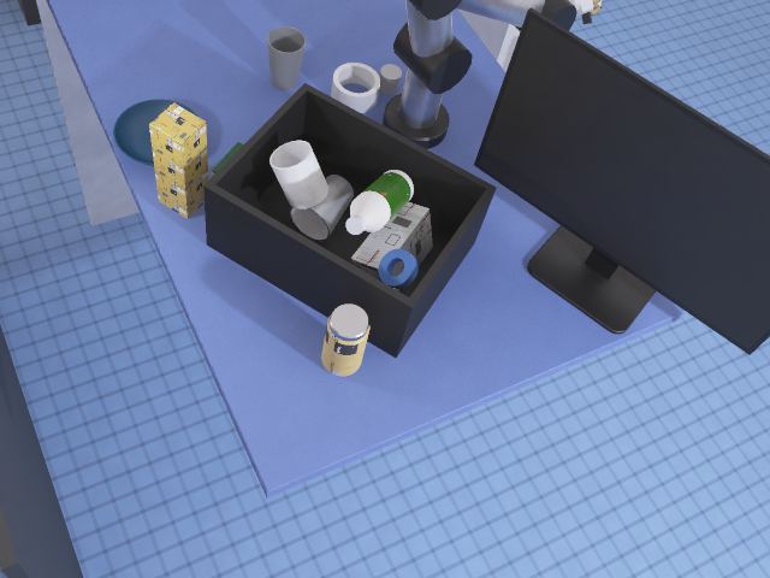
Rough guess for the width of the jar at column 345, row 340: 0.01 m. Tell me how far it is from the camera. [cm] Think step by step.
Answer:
Physical size ~ 6.5 cm
Edges: (324, 335), (365, 343)
Size in the image = sqrt((365 - 324)**2 + (343 - 335)**2) = 42 px
Focal length ~ 860 px
Depth = focal length * physical size / size in the image = 860 * 6.5 / 42 = 133.1 cm
